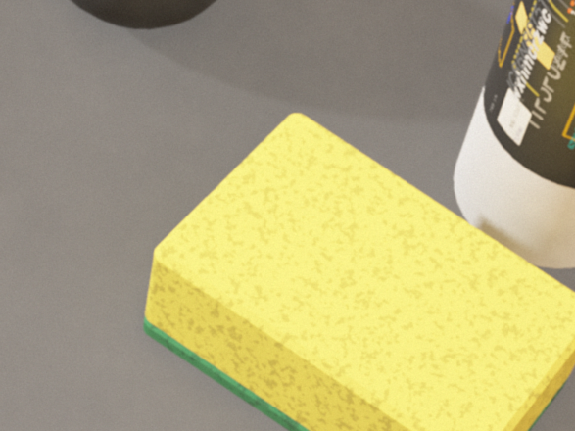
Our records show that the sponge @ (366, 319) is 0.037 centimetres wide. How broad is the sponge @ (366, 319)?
I think there's been a mix-up: it looks like 8 centimetres, not 0.037 centimetres.

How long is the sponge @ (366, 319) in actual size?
Approx. 11.5 centimetres.

